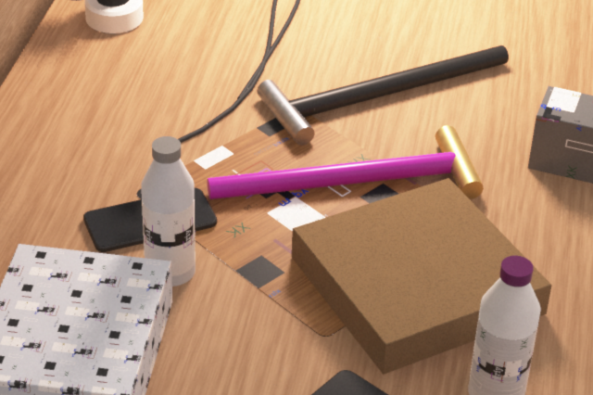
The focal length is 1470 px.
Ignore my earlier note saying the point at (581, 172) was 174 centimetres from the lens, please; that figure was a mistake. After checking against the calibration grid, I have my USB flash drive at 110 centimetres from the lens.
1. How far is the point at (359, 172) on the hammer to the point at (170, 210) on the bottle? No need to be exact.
29 centimetres
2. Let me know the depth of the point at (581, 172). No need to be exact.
176 centimetres
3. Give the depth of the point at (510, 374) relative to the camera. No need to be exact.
144 centimetres
